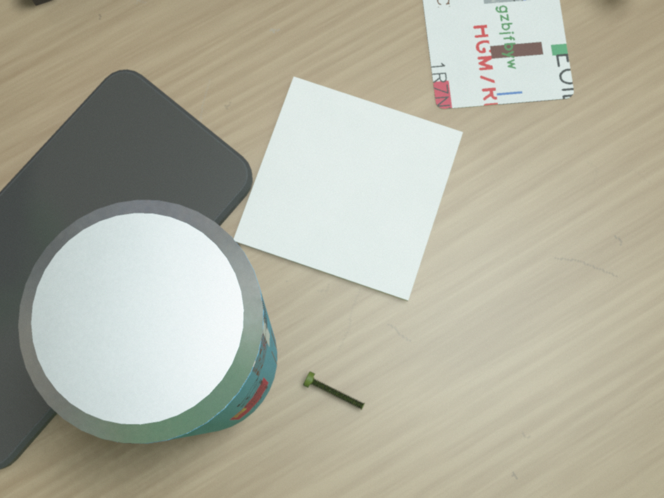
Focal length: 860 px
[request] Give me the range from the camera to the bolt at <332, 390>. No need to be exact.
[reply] 31 centimeters.
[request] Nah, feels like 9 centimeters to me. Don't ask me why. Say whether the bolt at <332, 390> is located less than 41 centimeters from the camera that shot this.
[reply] Yep.
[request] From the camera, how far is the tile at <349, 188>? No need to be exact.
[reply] 32 centimeters.
